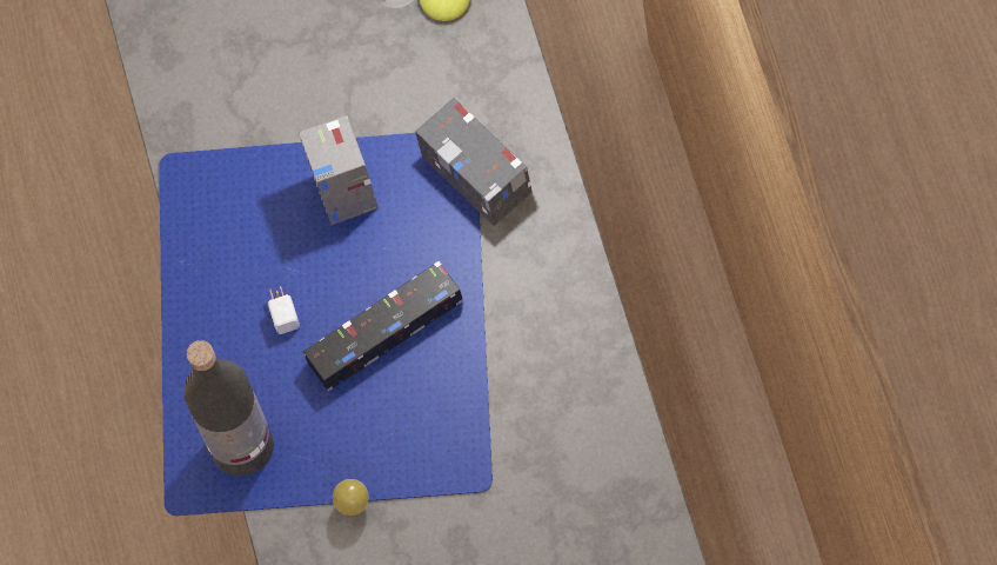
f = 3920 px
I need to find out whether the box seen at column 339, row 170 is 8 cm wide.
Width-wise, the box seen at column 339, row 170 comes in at 6 cm.
